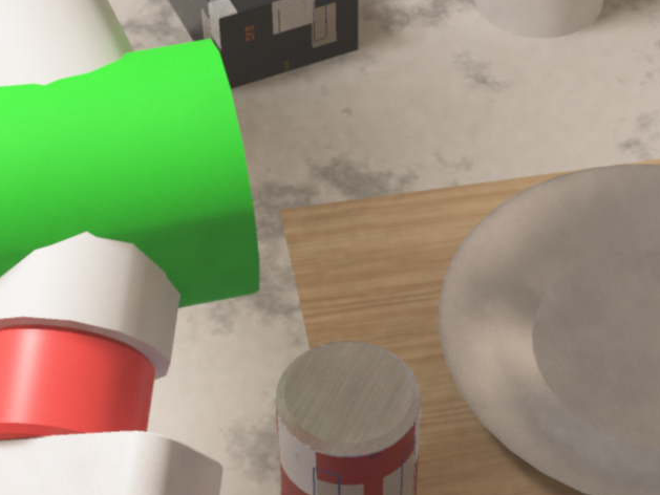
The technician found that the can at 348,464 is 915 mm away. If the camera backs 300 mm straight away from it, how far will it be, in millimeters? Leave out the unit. 1215
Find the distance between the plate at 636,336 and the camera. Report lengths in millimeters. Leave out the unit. 1152
